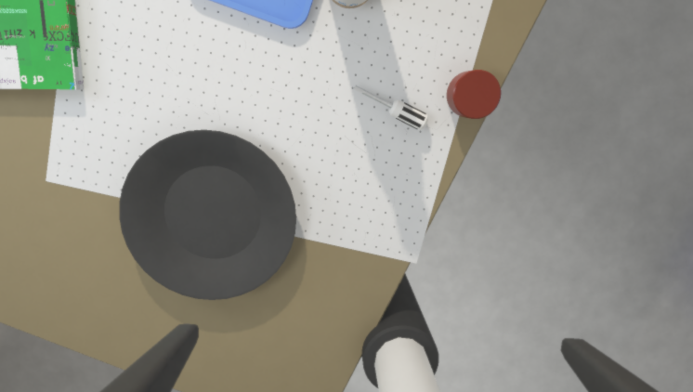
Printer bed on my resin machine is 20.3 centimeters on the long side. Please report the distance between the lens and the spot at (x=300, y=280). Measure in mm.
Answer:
about 548 mm
